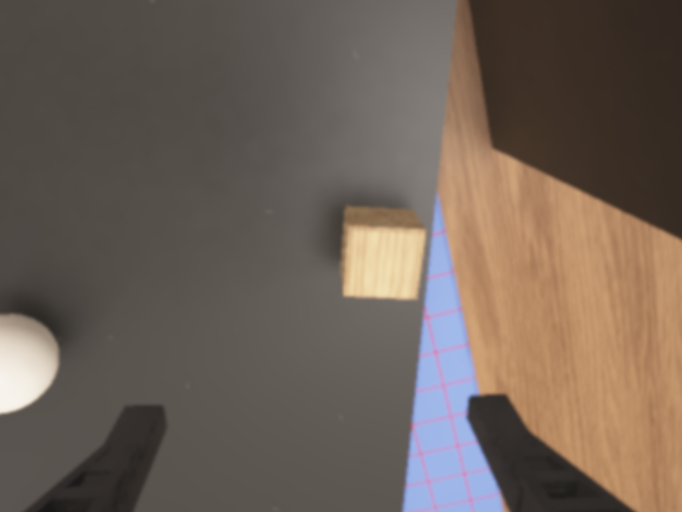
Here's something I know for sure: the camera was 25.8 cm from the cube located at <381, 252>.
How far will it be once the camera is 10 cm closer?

15.8 cm

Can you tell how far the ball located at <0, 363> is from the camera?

26.5 cm

